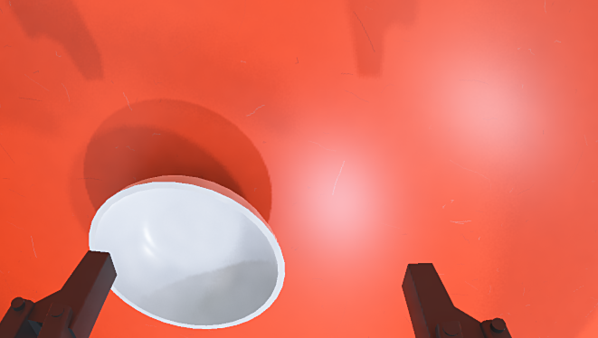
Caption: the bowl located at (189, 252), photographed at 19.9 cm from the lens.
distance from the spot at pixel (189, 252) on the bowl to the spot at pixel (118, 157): 6.2 cm
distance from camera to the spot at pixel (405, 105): 16.5 cm
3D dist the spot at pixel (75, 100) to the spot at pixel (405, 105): 14.8 cm
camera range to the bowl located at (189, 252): 19.9 cm
